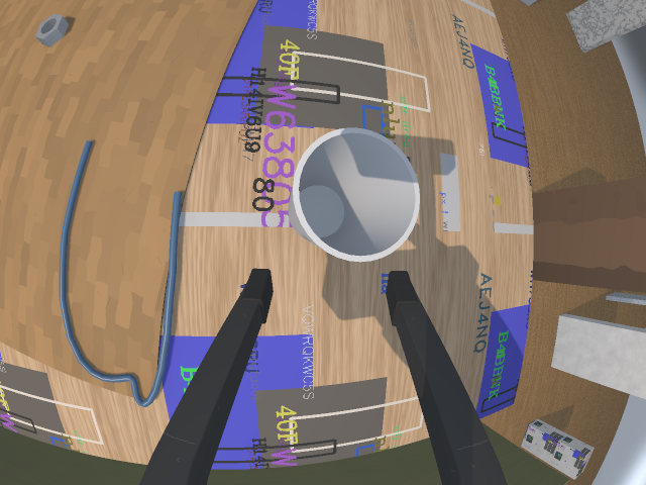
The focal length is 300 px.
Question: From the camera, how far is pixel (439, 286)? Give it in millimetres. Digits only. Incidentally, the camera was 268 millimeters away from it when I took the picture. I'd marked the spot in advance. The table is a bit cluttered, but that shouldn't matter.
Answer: 268

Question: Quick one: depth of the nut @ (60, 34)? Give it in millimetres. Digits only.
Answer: 163

